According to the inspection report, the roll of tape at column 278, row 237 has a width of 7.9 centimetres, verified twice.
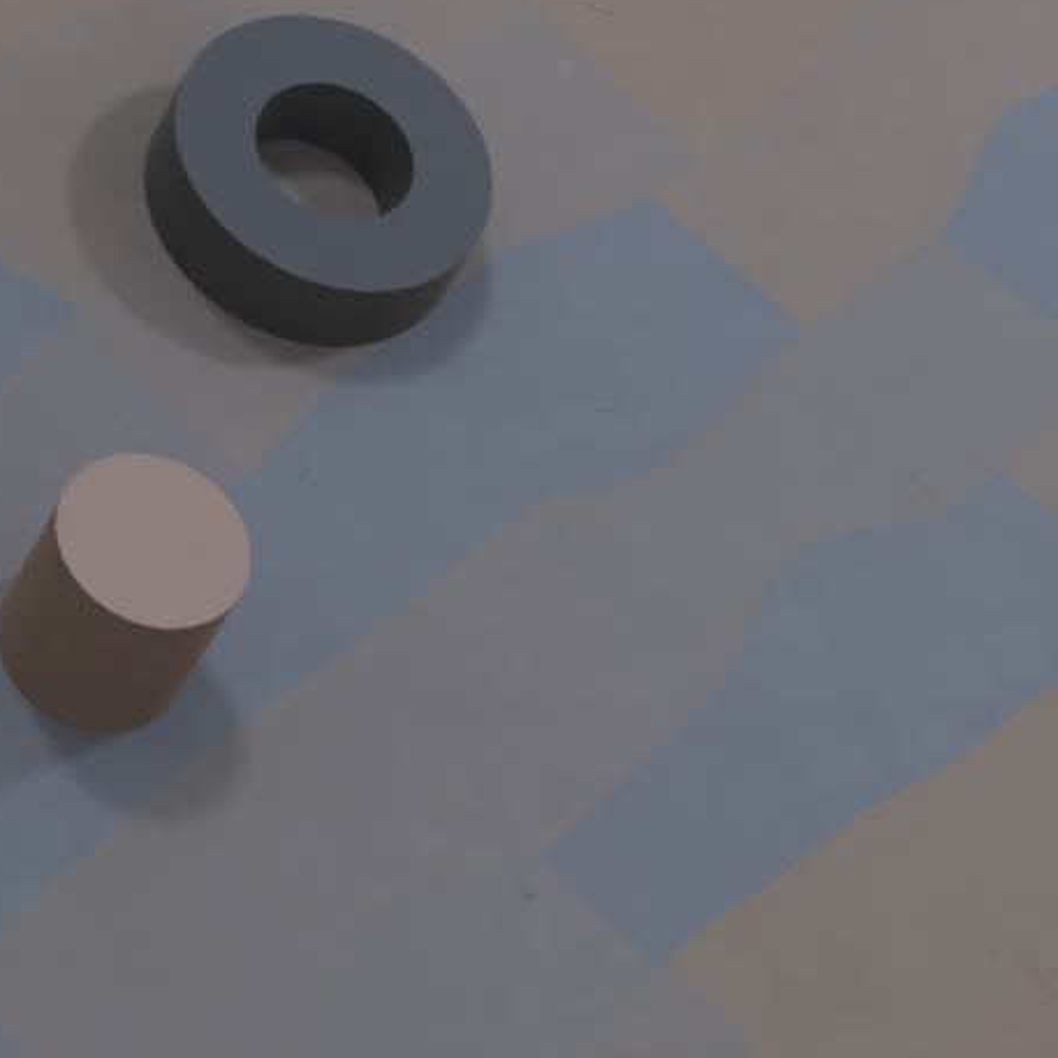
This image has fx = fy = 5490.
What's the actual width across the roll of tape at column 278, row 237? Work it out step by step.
Actual size ≈ 7.9 cm, as given
So the width is 7.9 cm.
